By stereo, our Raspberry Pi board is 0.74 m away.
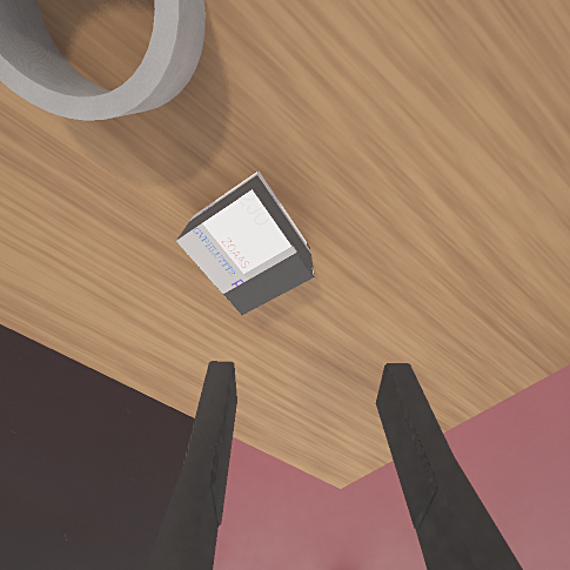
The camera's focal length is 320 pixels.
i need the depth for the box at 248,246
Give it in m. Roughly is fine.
0.18
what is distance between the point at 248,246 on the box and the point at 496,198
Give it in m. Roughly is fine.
0.16
